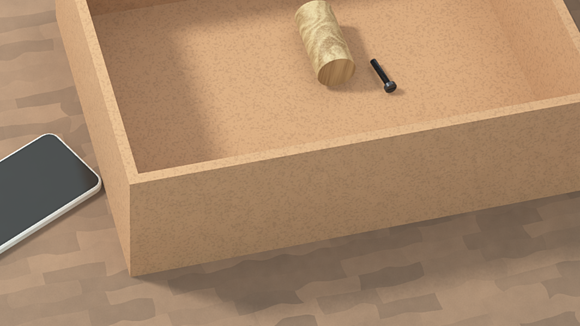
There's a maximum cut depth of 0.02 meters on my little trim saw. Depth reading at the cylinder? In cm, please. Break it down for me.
Actual span ≈ 8.1 cm
Endpoints: (308, 2), (341, 83)
Apparent span = sqrt((341 - 308)^2 + (83 - 2)^2) = 87 px
Focal length ≈ 2040 px
Distance = focal length * actual span / apparent span = 2040 * 8.1 / 87 = 189.9 cm
